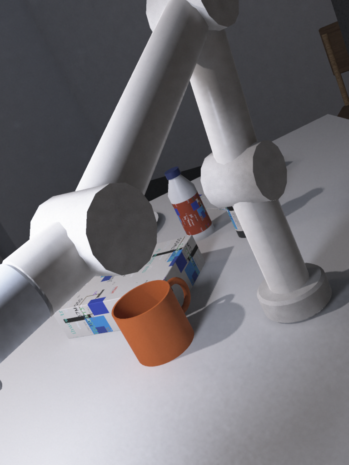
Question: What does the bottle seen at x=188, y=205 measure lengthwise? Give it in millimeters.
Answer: 152 millimeters

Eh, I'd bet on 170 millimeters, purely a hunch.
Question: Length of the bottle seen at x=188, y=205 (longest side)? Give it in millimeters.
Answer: 152 millimeters

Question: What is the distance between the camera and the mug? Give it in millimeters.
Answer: 675 millimeters

